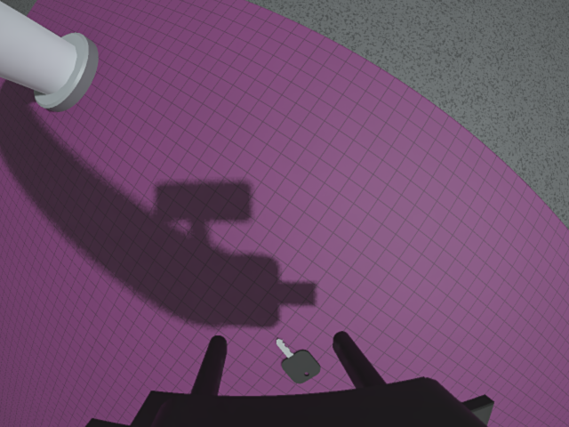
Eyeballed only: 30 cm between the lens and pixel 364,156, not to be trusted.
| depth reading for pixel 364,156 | 22 cm |
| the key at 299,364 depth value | 23 cm |
